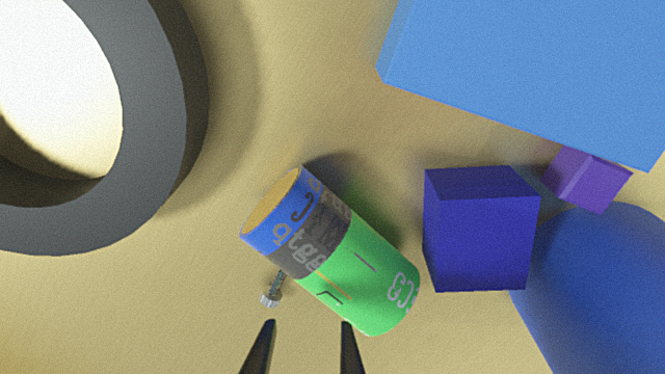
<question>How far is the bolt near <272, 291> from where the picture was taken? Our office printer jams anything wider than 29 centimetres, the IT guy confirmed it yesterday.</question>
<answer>Estimated at 17.2 centimetres.</answer>
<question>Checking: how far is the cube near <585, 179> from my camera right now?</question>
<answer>Approximately 13.6 centimetres.</answer>
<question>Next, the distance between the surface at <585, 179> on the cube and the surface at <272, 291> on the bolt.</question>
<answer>Estimated: 12.5 centimetres.</answer>
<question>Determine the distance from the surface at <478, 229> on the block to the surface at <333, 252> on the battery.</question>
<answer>It comes to 4.8 centimetres.</answer>
